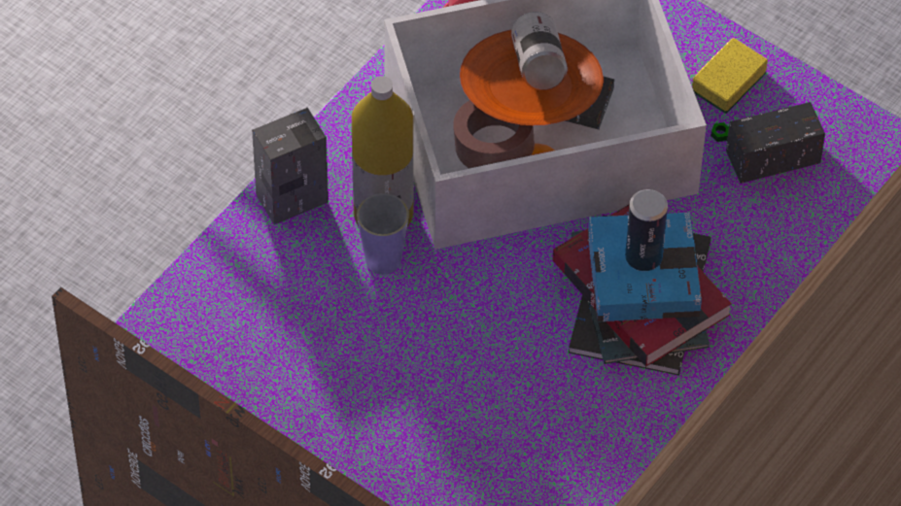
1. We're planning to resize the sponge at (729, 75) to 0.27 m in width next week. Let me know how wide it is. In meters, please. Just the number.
0.08
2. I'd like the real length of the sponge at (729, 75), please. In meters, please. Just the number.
0.11
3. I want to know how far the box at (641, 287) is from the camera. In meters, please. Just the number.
4.91
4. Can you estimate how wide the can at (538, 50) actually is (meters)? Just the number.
0.06
